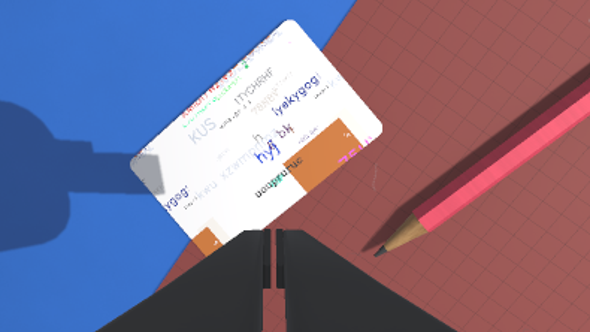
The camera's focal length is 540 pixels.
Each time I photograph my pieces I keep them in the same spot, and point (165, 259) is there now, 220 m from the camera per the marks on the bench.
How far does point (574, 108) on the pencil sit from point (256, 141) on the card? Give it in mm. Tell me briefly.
~110 mm
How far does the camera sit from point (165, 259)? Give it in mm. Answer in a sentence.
Roughly 220 mm. The 220 m figure must have the wrong number or unit.
